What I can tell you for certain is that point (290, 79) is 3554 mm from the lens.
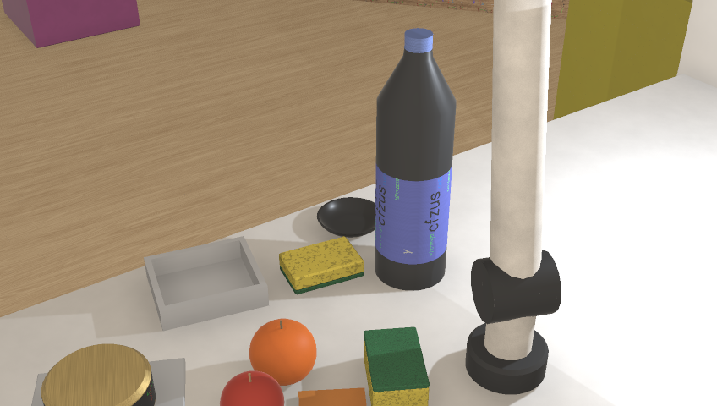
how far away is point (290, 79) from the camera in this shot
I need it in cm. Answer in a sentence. Seen from the camera, point (290, 79) lies at a depth of 355.4 cm.
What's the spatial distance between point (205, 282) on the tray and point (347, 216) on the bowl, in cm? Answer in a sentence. From point (205, 282) on the tray to point (347, 216) on the bowl it is 22.3 cm.
